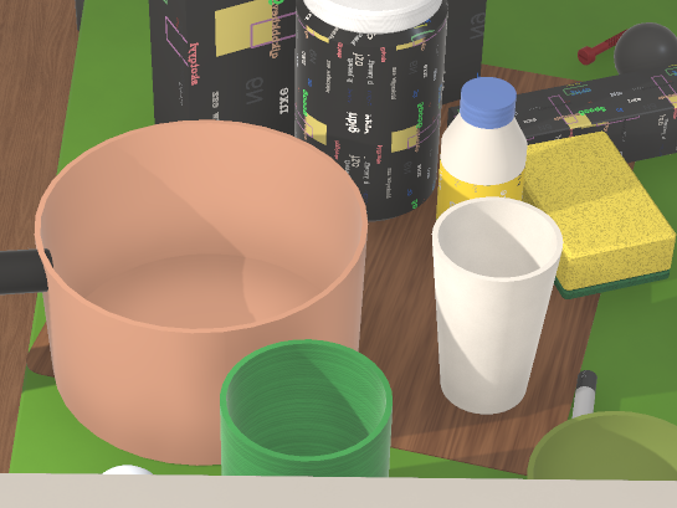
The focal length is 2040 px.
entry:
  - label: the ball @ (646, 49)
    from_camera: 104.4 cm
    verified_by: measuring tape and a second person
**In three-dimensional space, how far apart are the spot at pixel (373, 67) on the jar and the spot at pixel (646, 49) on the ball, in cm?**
19.2 cm

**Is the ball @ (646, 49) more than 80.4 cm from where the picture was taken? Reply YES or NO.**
YES

